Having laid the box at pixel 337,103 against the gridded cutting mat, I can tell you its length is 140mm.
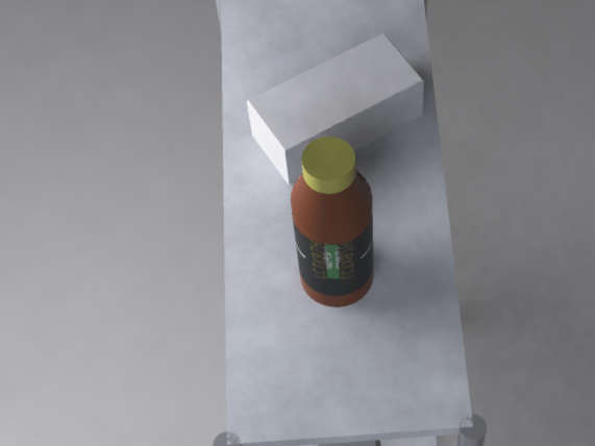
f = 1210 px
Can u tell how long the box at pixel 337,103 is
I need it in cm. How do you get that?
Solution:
True size = 14.0 cm (your figure)
Answer: 14.0 cm
